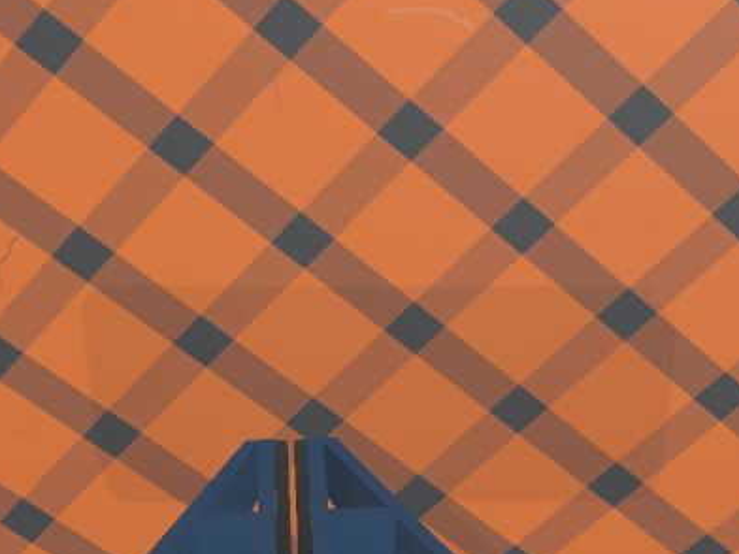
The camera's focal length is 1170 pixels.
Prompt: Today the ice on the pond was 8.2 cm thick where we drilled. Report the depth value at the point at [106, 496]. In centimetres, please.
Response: Around 17.3 cm

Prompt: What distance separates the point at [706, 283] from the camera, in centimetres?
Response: Around 16.2 cm

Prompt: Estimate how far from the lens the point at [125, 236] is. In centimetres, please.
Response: Around 15.3 cm

